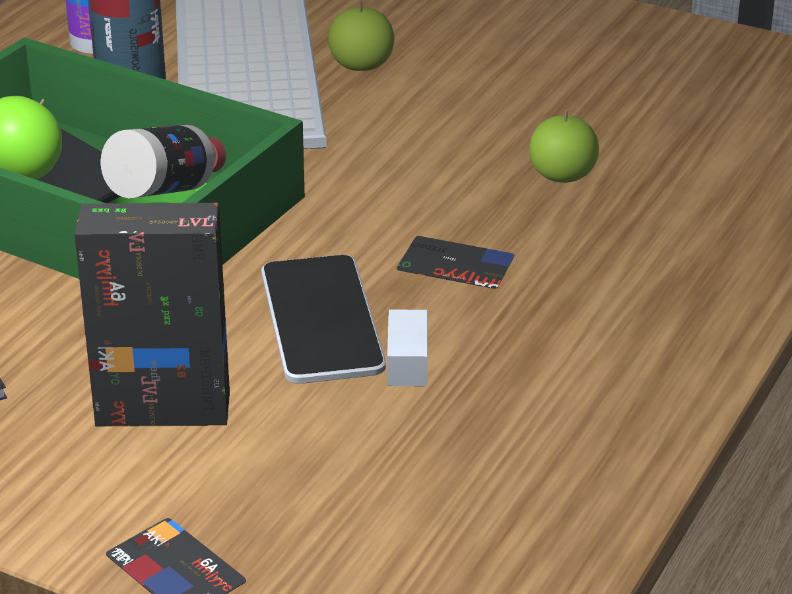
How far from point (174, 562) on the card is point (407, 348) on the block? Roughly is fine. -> 26 cm
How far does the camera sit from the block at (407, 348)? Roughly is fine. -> 145 cm
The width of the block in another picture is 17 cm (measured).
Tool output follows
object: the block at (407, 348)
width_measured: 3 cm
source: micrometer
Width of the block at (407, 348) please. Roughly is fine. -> 3 cm
